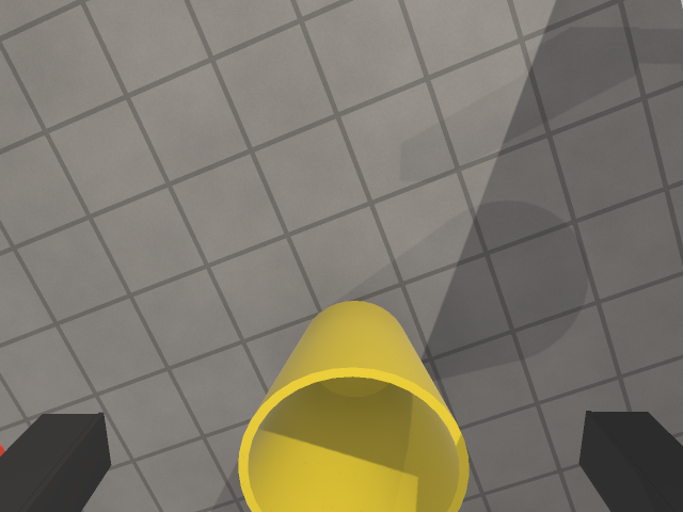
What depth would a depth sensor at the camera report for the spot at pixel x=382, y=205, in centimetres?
It's 22.9 centimetres away.
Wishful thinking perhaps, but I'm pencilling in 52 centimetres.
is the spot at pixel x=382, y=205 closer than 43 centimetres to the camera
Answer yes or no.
yes
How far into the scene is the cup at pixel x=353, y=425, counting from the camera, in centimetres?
Approximately 23 centimetres.
